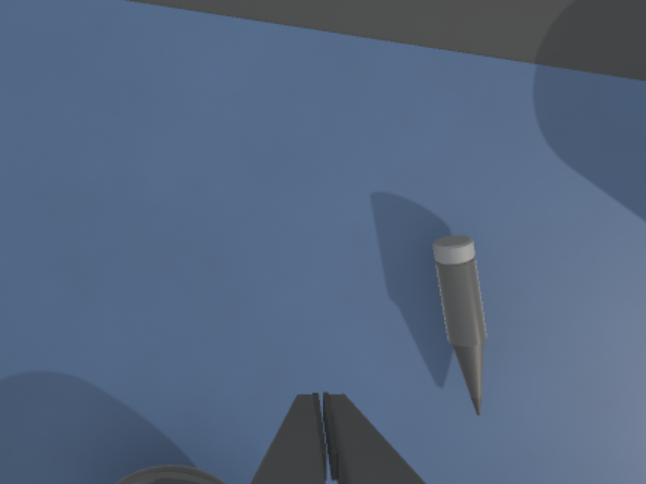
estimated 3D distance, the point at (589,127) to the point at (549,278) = 6.9 cm
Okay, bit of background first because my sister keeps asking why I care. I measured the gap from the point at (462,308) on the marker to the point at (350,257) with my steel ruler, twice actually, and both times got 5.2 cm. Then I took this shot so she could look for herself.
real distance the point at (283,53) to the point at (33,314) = 16.1 cm
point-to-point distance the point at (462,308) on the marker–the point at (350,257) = 5.2 cm
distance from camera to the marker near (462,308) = 26.9 cm
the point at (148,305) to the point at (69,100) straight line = 9.6 cm
